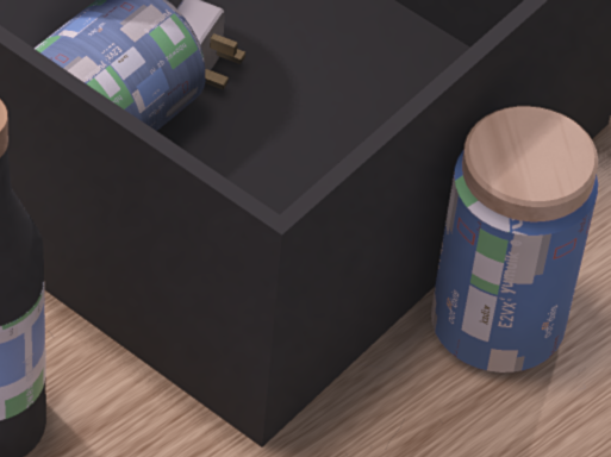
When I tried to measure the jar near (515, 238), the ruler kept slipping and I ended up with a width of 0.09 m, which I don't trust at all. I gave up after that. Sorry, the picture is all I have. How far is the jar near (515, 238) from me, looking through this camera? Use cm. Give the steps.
Physical size ≈ 6.9 cm
Endpoints: (446, 225), (582, 253)
Size in pixels = √((582 − 446)² + (253 − 225)²) = 139 px
Focal length ≈ 2700 px
Distance = focal length × physical size ÷ size in pixels = 2700 × 6.9 ÷ 139 = 134.0 cm
